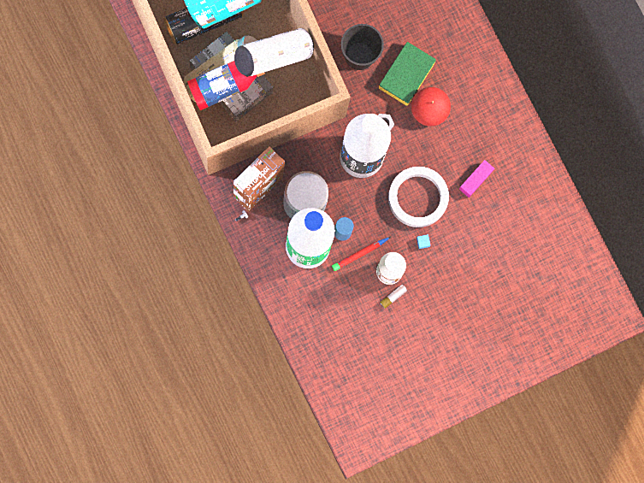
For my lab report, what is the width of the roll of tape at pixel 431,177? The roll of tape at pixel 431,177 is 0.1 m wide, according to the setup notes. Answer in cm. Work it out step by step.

Real size = 10.0 cm (your figure)
So the width is 10.0 cm.
